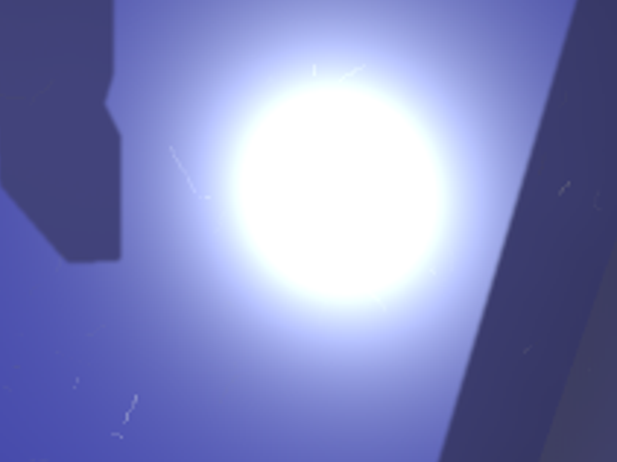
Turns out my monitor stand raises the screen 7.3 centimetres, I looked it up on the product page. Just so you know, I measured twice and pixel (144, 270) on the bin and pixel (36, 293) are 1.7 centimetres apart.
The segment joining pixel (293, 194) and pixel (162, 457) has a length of 5.1 centimetres.
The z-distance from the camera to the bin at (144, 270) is 16.2 centimetres.
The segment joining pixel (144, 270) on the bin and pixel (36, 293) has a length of 1.7 centimetres.
